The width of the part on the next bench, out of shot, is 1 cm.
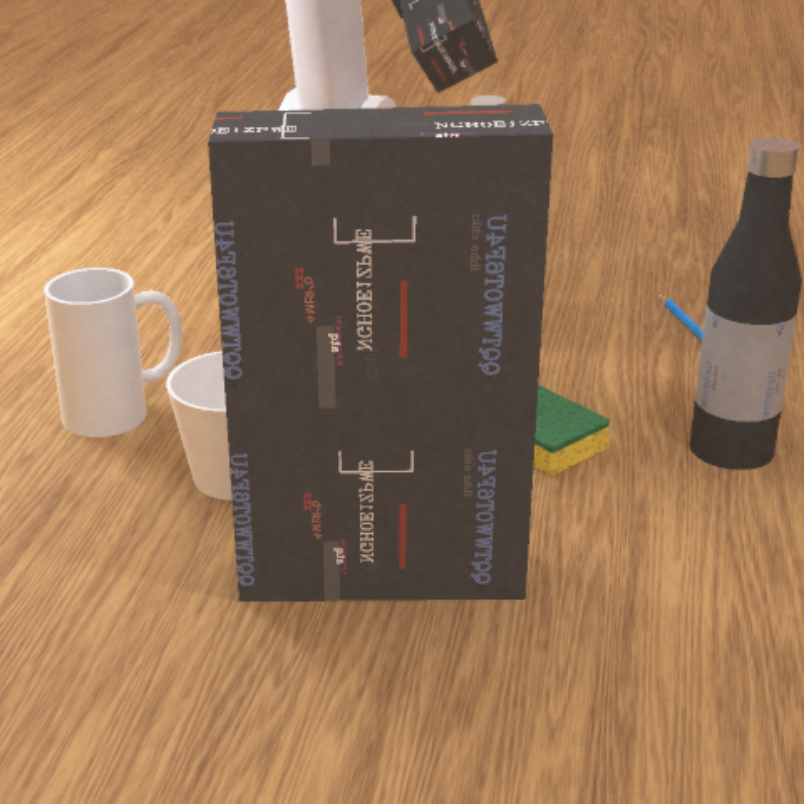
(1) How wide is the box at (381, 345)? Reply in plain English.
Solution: Width-wise, the box at (381, 345) comes in at 17.9 cm.
